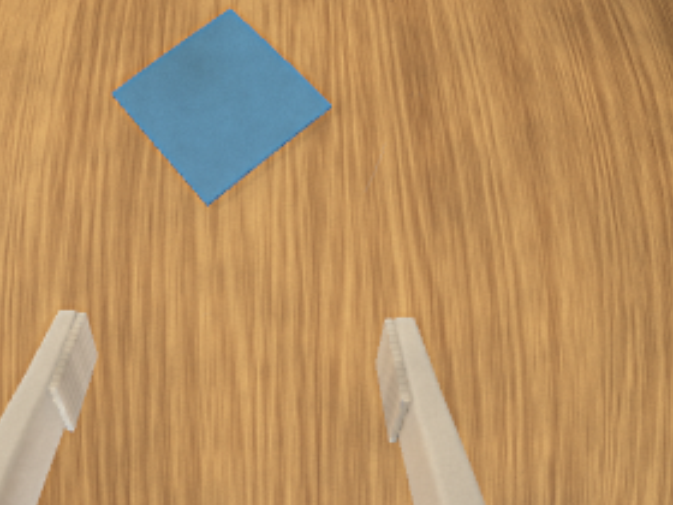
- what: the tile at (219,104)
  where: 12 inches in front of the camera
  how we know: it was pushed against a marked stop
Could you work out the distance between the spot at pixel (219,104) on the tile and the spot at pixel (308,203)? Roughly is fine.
Around 3 inches.
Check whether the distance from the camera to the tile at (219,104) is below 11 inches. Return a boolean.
False
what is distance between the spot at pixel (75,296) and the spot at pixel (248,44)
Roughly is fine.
Around 7 inches.
